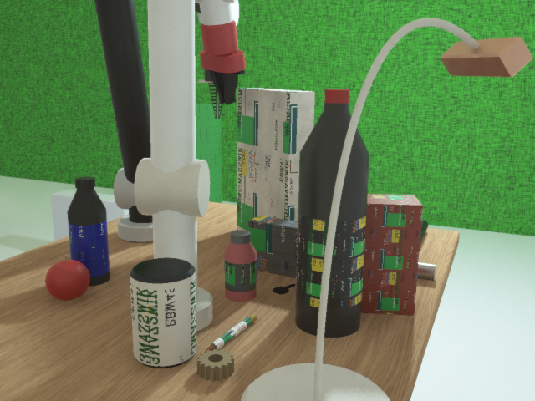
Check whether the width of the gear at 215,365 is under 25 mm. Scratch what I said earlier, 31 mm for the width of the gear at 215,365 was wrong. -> Nope
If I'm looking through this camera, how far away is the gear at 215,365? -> 598 mm
